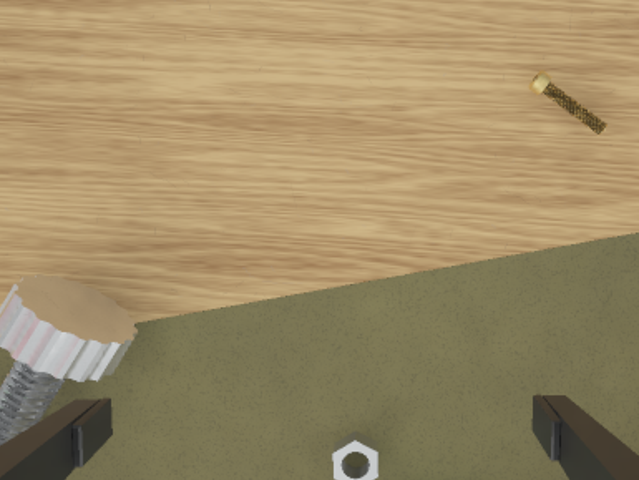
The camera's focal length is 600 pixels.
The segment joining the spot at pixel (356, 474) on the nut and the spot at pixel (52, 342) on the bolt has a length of 13.4cm.
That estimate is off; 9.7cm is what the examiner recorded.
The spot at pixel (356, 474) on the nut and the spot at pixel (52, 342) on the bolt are 9.7cm apart.
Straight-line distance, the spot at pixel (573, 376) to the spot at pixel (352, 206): 9cm.
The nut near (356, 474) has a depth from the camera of 19.1cm.
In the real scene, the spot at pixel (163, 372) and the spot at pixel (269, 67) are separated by 10.1cm, point to point.
